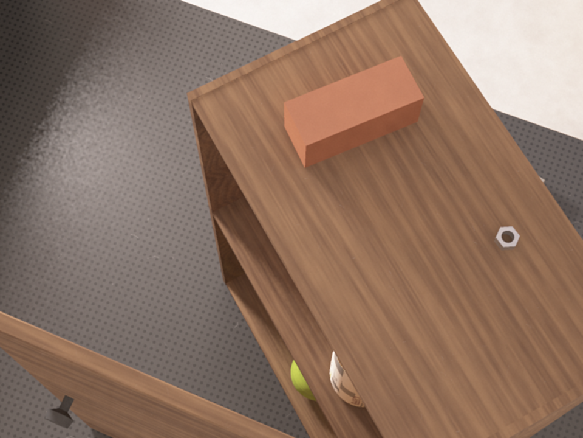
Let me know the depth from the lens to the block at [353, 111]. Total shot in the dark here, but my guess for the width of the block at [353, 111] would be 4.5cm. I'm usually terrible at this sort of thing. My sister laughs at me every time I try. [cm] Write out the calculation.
Physical span ≈ 5.5 cm
Opposite edges: (341, 79), (366, 142)
Span in the image = √((366 - 341)² + (142 - 79)²) = 68 px
Focal length ≈ 1020 px
Depth = focal length · physical span / span in the image = 1020 · 5.5 / 68 = 82.5 cm
